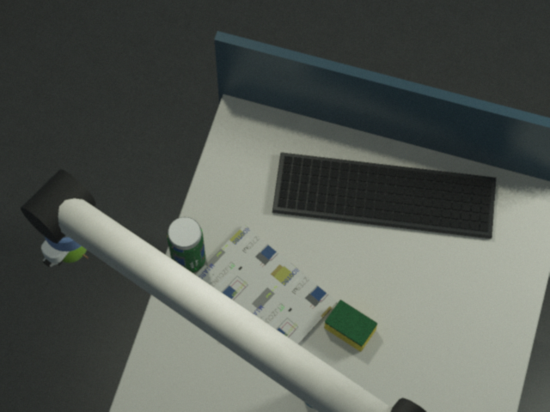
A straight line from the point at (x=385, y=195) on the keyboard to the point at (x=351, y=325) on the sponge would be 0.29 meters long.
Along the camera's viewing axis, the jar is 2.44 meters out.
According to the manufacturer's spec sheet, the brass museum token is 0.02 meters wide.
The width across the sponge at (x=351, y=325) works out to 0.06 meters.
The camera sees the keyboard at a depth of 2.62 meters.
